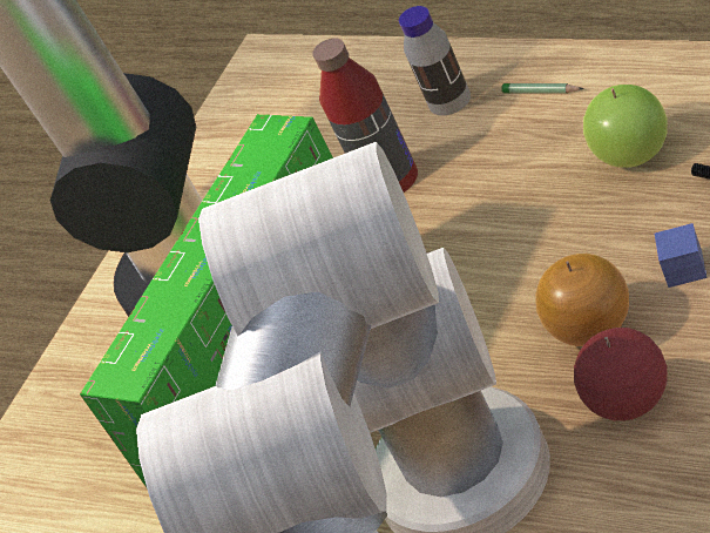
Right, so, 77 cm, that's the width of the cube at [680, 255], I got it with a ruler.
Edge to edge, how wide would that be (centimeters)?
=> About 4 cm, going by the photo. Is 77 cm a typo?
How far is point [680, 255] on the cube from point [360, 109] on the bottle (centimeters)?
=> Approx. 33 cm
